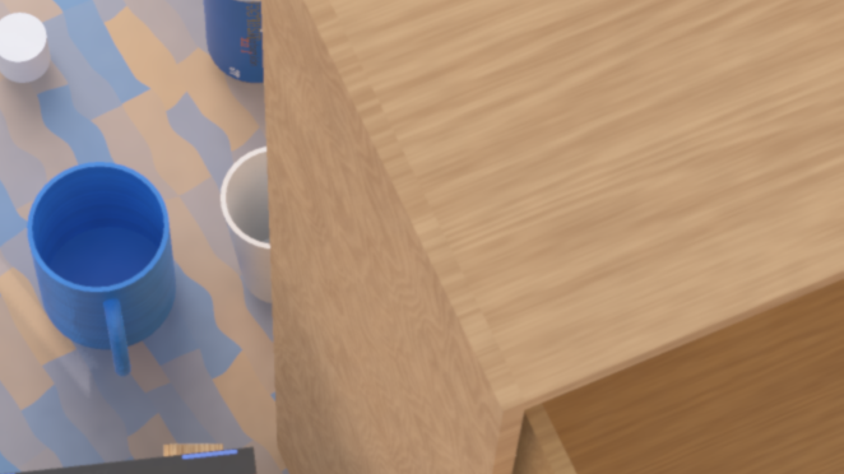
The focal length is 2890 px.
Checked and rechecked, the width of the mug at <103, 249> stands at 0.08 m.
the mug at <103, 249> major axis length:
0.13 m
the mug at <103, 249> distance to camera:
1.78 m
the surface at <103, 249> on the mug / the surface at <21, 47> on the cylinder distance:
0.14 m
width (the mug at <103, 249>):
0.08 m
